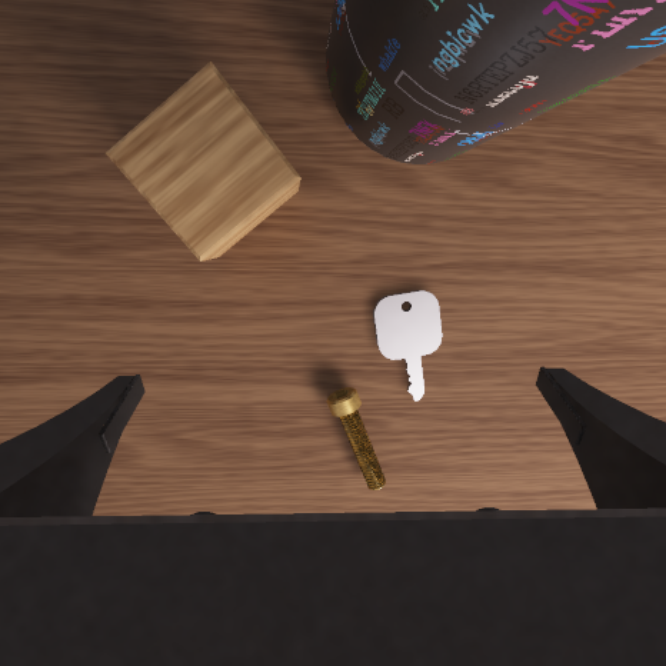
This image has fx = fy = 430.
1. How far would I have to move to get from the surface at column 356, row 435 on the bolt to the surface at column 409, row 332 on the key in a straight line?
4.5 cm.
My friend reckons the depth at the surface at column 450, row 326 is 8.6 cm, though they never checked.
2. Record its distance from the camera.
17.2 cm.
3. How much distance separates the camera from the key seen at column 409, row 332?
16.8 cm.
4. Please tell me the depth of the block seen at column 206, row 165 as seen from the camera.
11.7 cm.
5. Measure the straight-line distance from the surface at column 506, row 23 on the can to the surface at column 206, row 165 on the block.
8.1 cm.
